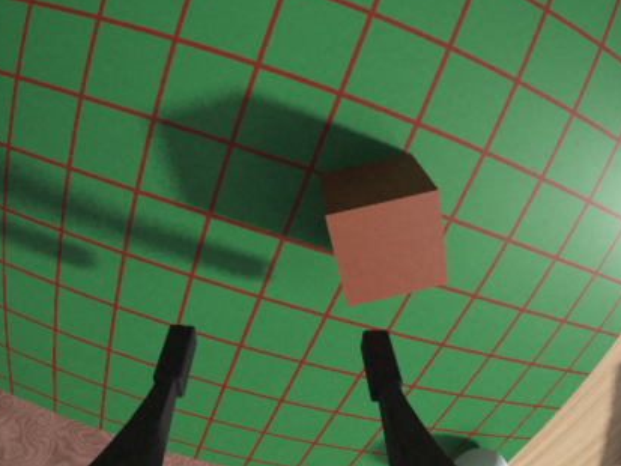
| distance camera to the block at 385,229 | 11.1 cm |
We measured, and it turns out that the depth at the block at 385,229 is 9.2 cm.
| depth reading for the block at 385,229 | 9.2 cm |
